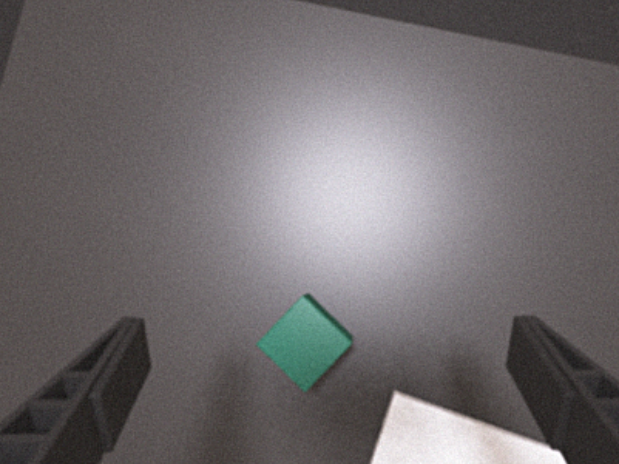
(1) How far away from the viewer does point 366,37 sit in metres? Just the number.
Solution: 0.281
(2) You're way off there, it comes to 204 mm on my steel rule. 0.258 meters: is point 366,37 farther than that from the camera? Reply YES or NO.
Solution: NO.
